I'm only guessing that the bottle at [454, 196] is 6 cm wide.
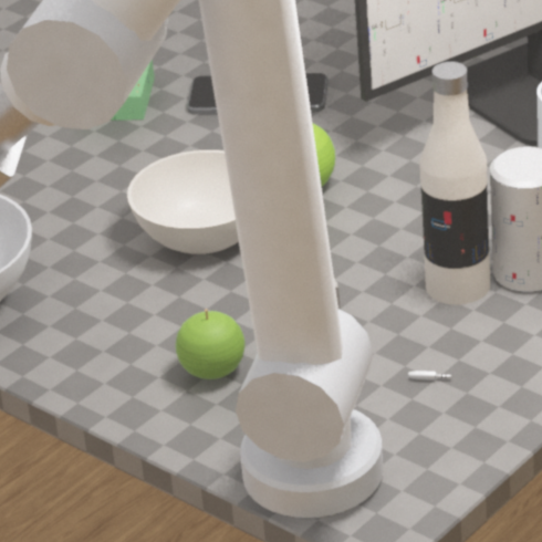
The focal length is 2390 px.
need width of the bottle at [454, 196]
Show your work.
Depth: about 214.3 cm
Endpoints: (420, 184), (486, 182)
Size in the image = sqrt((486 - 420)^2 + (184 - 182)^2) = 66 px
Actual size = depth * size in the image / focal length = 214.3 * 66 / 2390 = 5.9 cm
